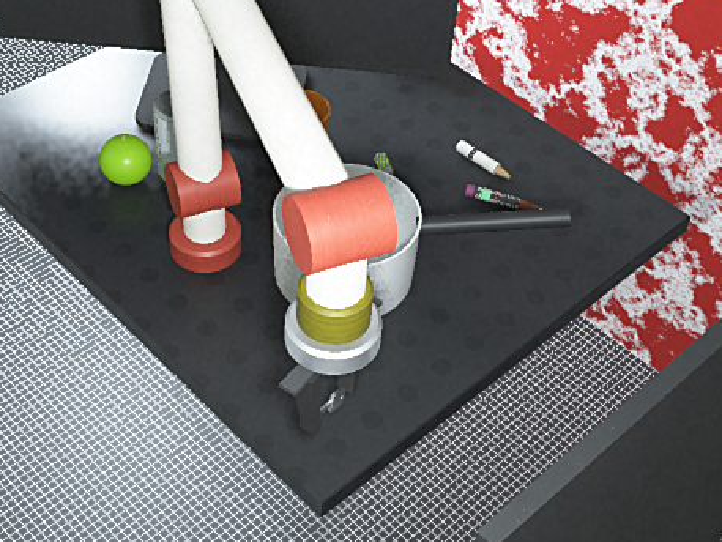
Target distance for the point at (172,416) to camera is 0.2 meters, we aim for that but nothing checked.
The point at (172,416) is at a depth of 2.1 meters.
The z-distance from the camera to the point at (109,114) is 1.6 meters.
